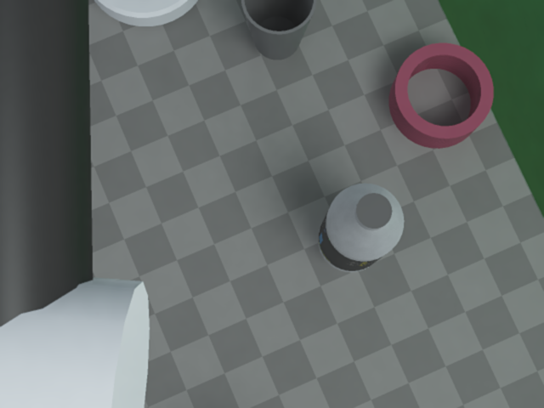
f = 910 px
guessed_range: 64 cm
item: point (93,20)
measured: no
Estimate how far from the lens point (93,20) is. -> Around 100 cm
